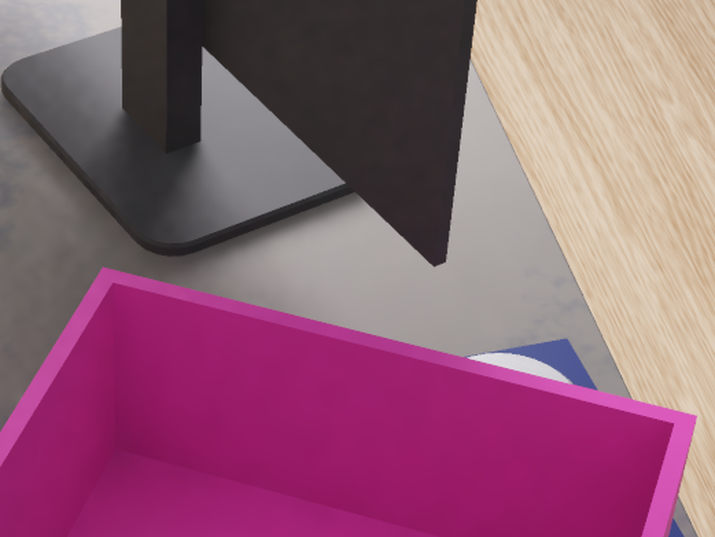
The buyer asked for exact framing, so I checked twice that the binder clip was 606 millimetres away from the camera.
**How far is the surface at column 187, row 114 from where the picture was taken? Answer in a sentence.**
It's about 1320 millimetres away.

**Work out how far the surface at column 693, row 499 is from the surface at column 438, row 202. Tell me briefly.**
Just about 1278 millimetres.

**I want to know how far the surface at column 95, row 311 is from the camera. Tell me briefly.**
Around 1043 millimetres.

